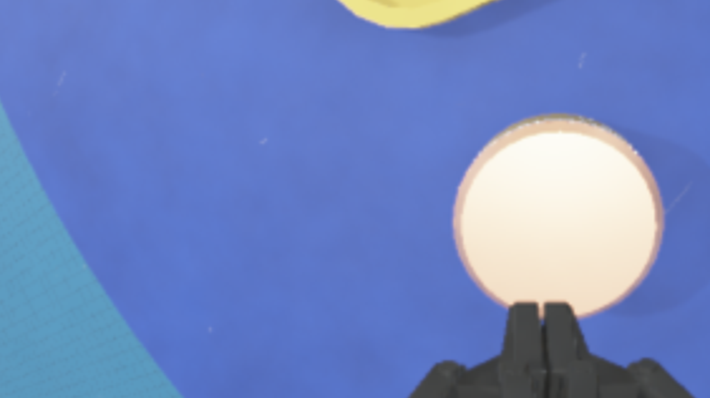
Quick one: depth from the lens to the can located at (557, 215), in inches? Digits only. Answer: 8.4
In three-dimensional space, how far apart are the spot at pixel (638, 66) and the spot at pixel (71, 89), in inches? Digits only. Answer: 12.4
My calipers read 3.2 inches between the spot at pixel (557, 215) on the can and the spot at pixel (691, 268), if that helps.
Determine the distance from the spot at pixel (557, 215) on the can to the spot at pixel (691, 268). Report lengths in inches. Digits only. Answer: 3.2
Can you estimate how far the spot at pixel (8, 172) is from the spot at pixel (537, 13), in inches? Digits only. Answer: 13.9
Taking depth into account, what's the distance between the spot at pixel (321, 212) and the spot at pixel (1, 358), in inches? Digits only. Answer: 13.7
